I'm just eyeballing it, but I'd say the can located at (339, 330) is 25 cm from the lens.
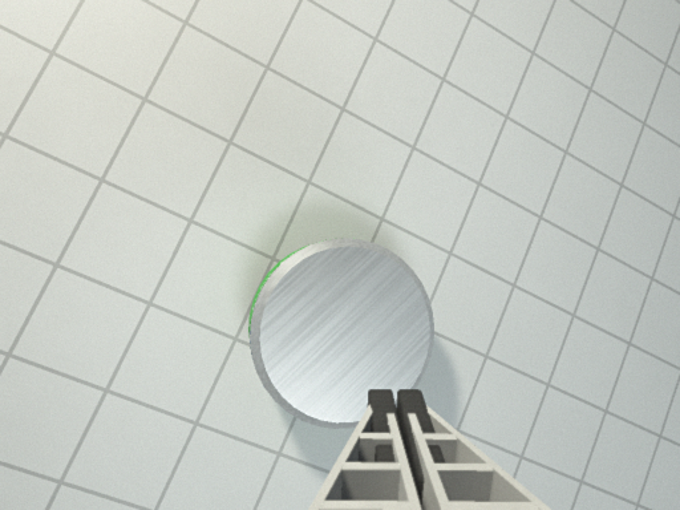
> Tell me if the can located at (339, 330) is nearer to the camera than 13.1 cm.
no
